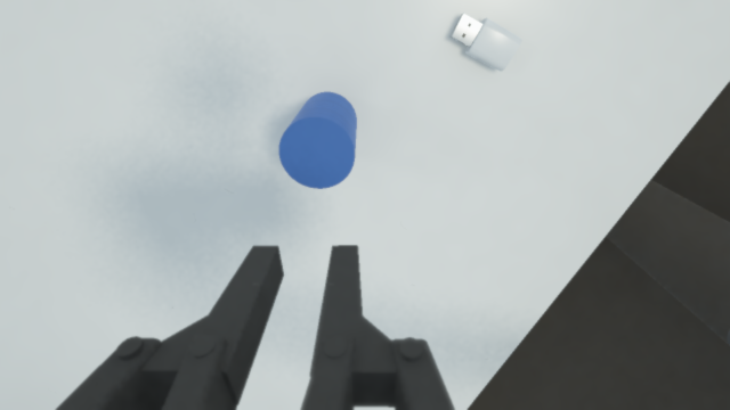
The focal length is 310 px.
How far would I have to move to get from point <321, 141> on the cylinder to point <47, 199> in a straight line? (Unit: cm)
Going straight from point <321, 141> on the cylinder to point <47, 199> covers 22.4 cm.
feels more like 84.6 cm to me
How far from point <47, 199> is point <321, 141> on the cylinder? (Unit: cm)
The vector from point <321, 141> on the cylinder to point <47, 199> has a length of 22.4 cm.
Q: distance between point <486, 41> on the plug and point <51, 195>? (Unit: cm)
As the crow flies, point <486, 41> on the plug to point <51, 195> is 30.4 cm.
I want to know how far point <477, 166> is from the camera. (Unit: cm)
The distance between the lens and point <477, 166> is 21.2 cm.
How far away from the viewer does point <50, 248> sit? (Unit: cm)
Measured from the camera, point <50, 248> is 24.6 cm away.
